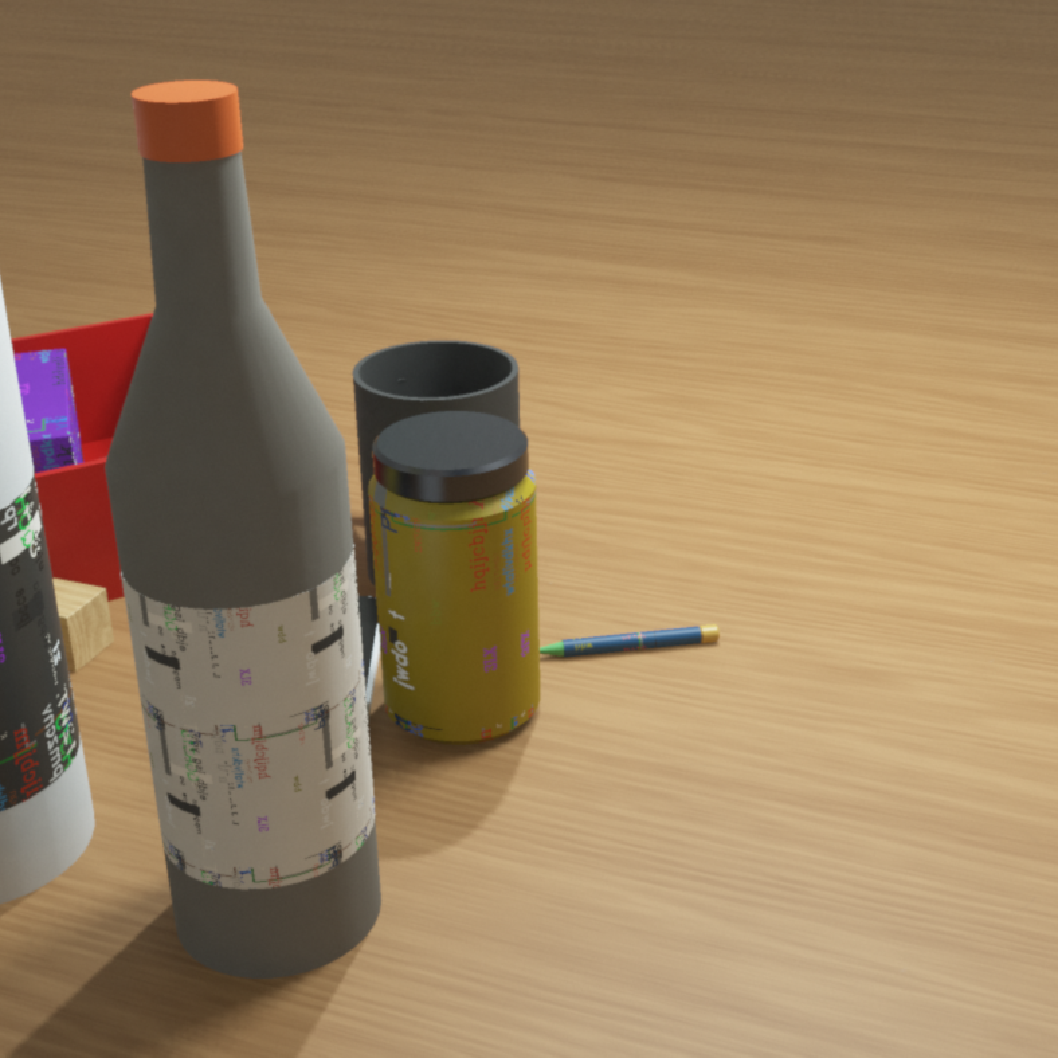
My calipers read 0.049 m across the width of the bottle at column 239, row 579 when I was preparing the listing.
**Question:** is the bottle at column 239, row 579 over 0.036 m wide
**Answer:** Yes

